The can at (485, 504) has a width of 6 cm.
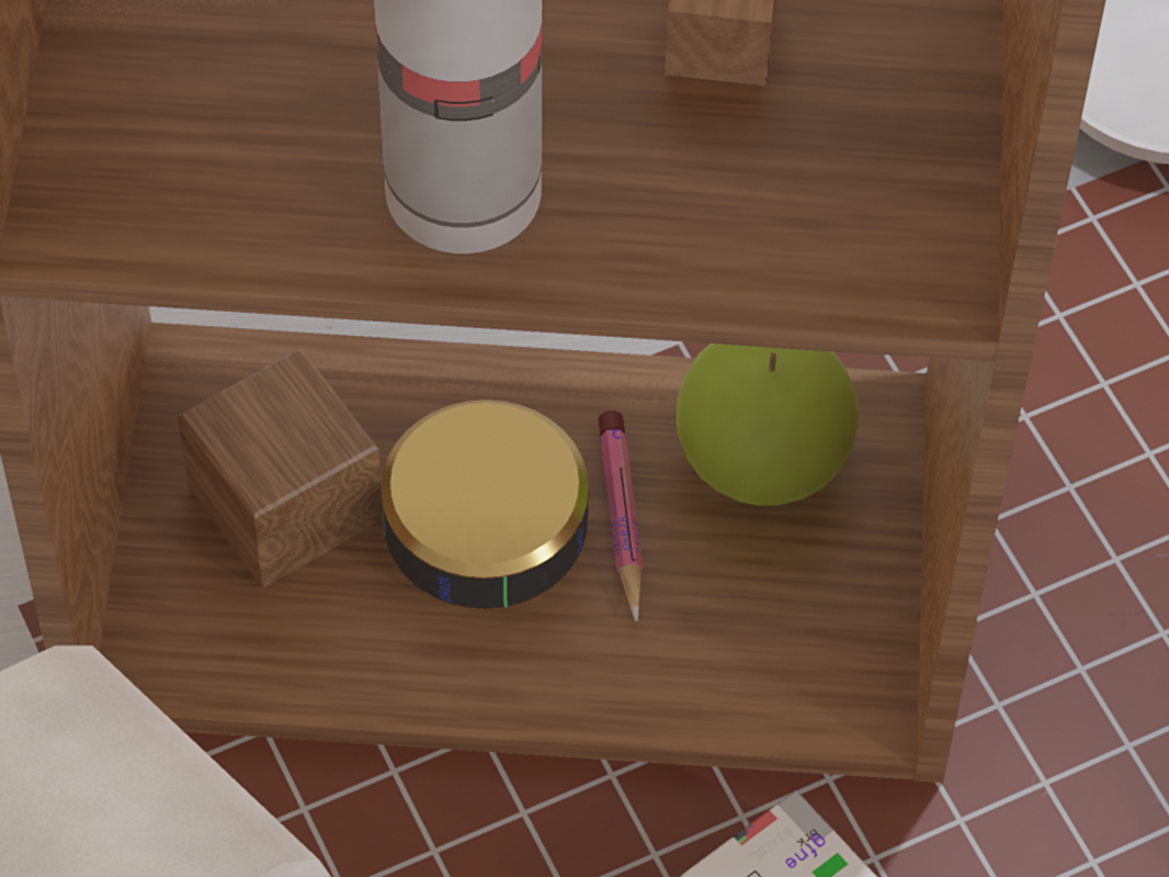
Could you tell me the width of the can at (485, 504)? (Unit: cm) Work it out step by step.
Physical span ≈ 6.0 cm (your figure)
So the width is 6.0 cm.
